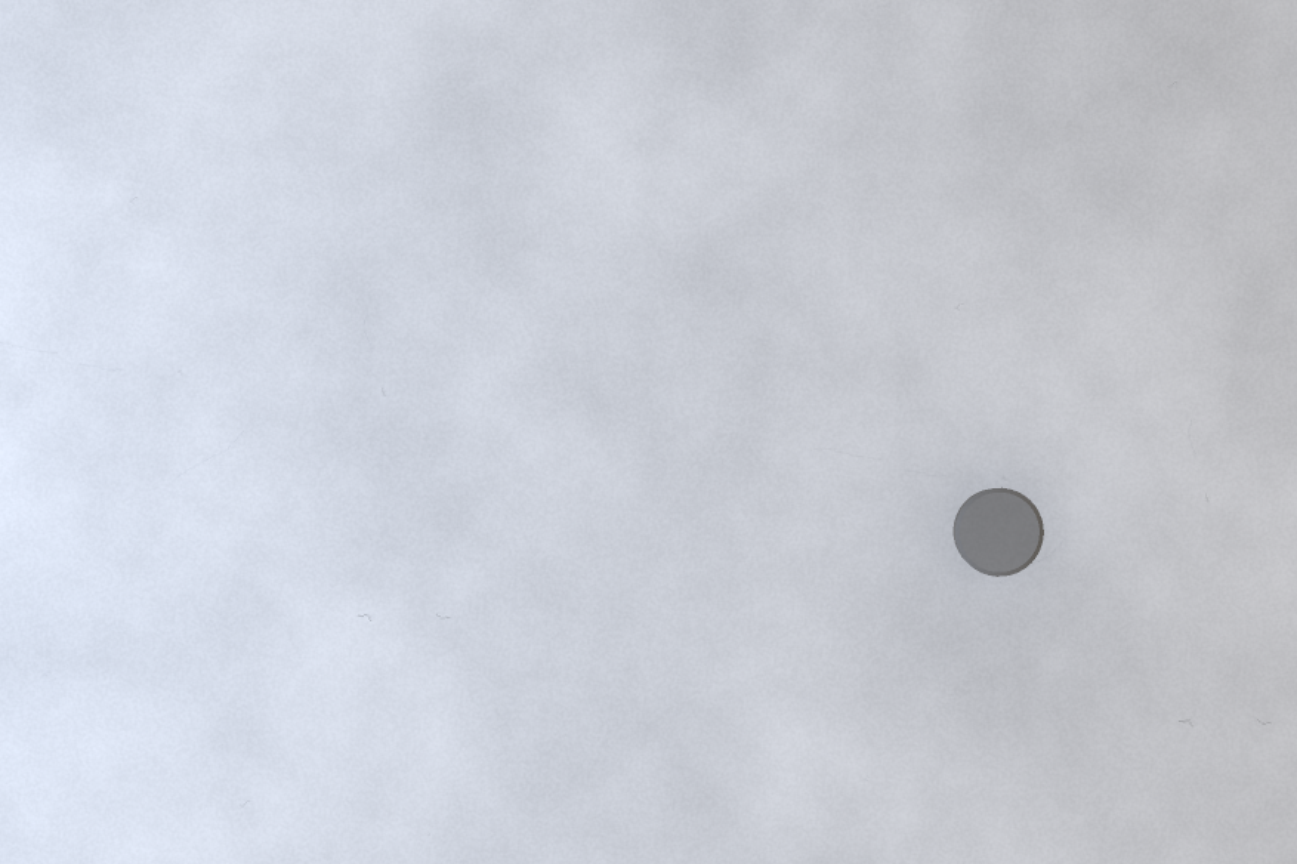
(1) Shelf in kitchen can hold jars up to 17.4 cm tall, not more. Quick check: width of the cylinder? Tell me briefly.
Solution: Something like 1.9 cm.
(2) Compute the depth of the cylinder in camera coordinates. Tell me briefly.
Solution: It's 56.1 cm away.
